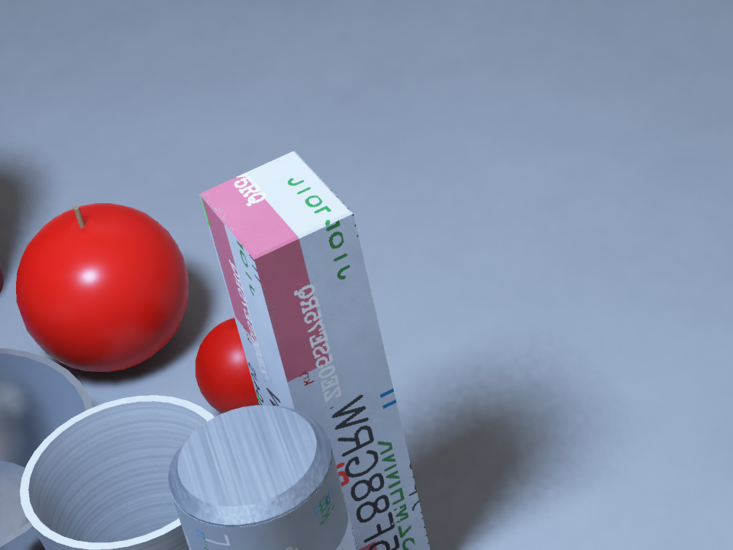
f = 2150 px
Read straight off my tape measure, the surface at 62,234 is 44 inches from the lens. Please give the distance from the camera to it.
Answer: That's 44 inches.
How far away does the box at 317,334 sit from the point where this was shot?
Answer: Depth: 35 inches.
